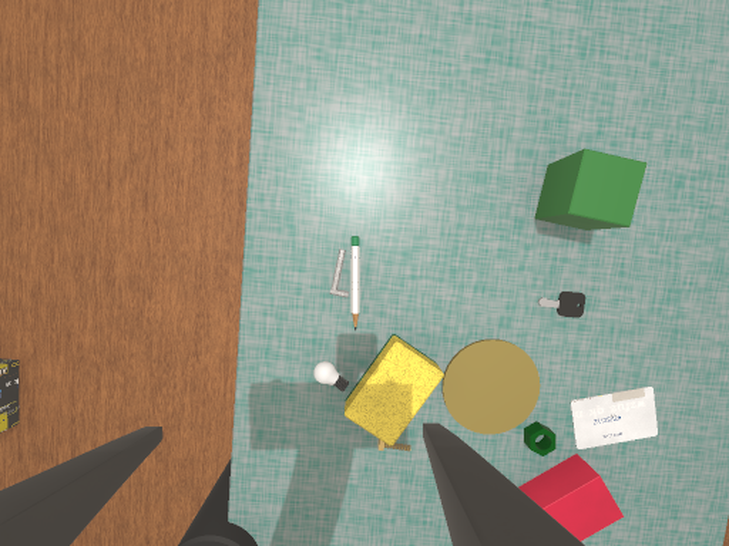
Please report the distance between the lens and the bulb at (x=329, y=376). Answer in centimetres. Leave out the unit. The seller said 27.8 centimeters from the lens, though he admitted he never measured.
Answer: 30.5
